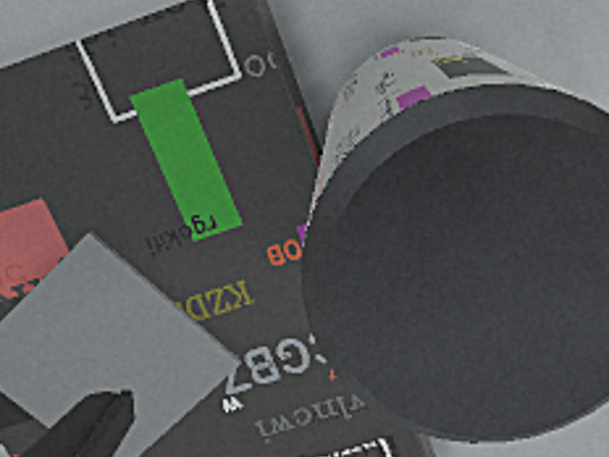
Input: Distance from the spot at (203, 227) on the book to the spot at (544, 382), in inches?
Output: That's roughly 4.9 inches.
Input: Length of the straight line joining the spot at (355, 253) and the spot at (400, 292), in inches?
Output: 0.4 inches or so.
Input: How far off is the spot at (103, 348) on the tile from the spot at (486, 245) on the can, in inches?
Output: That's roughly 6.1 inches.
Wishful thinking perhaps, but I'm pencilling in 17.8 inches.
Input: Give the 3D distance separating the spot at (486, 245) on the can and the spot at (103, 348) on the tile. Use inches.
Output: That's roughly 6.1 inches.
